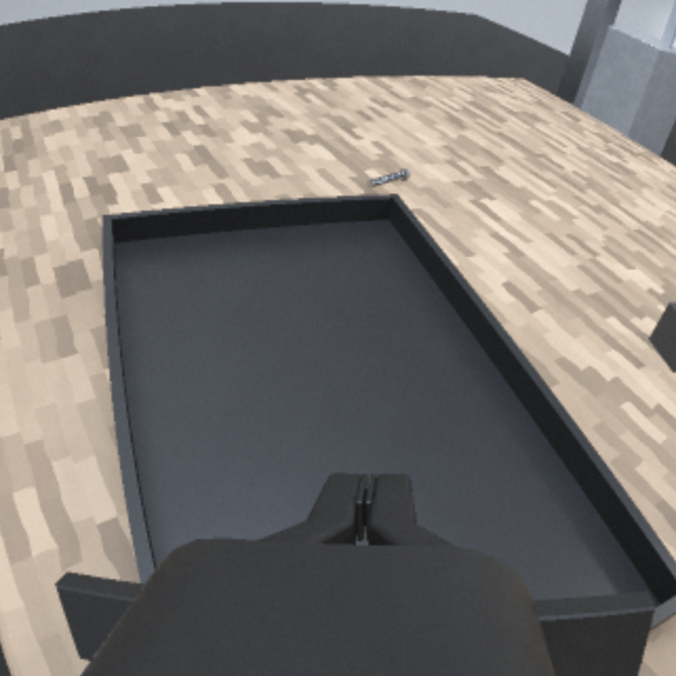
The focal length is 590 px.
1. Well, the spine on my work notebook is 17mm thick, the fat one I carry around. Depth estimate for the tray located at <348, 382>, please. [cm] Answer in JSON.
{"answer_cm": 26}
